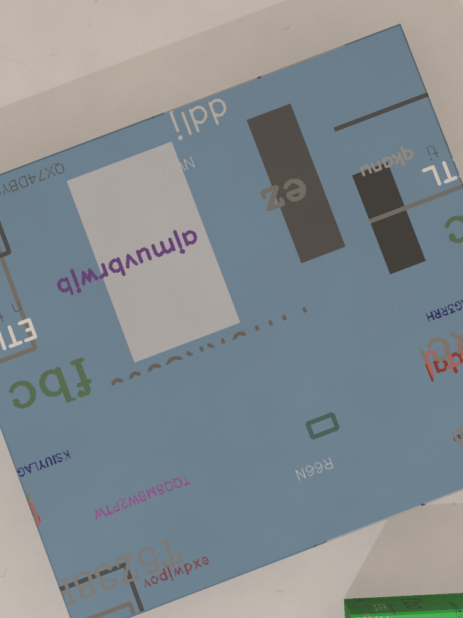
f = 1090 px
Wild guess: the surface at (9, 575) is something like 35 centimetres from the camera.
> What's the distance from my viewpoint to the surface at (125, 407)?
~40.3 centimetres
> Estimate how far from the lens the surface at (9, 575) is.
~42.6 centimetres
